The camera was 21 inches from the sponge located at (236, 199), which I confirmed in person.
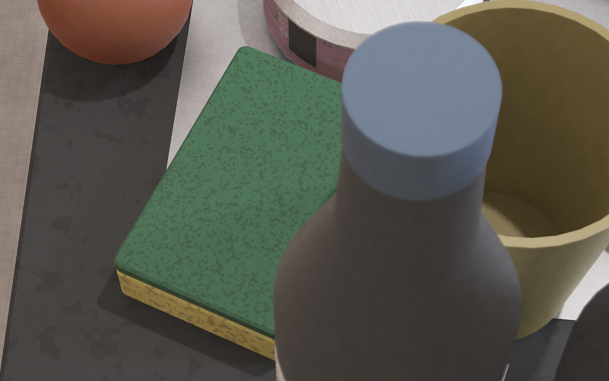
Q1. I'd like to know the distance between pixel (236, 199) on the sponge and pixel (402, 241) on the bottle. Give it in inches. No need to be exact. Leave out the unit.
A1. 8

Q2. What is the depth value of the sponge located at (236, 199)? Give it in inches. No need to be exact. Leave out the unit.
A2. 21

